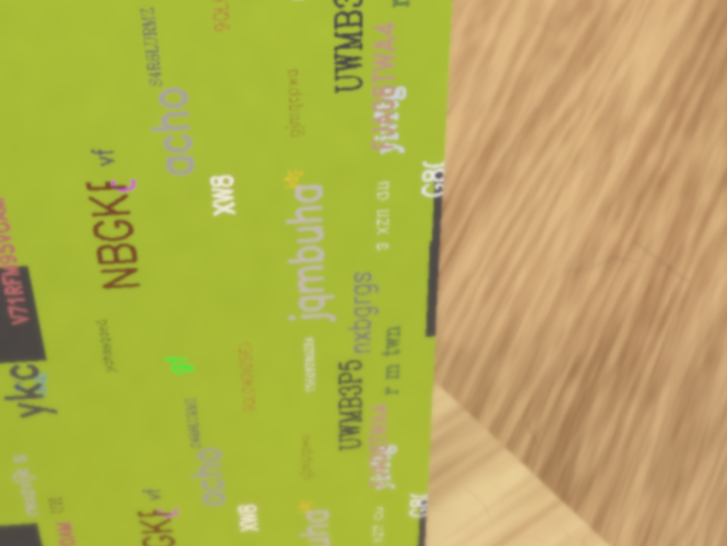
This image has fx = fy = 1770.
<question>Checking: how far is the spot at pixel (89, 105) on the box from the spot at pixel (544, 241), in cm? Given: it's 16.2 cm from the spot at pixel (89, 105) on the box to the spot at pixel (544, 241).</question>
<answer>16.2</answer>
